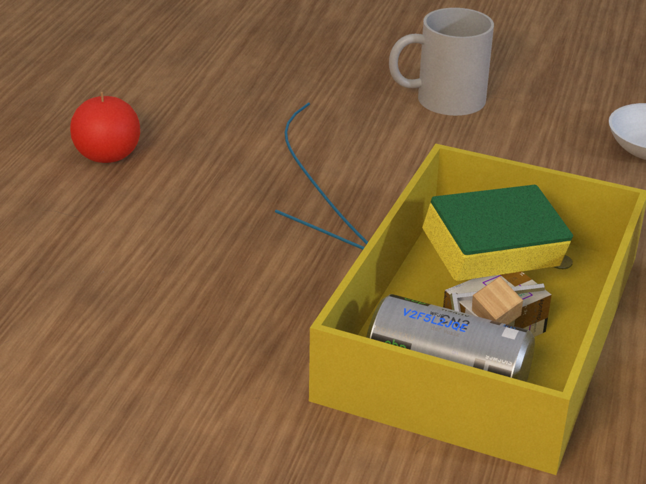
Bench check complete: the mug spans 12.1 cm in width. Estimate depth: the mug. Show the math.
Real size ≈ 12.1 cm, as given
Opposite edges: (389, 54), (489, 65)
Size in the image = √((489 − 389)² + (65 − 54)²) = 101 px
Focal length ≈ 1240 px
Distance = focal length × real size ÷ size in the image = 1240 × 12.1 ÷ 101 = 148.6 cm
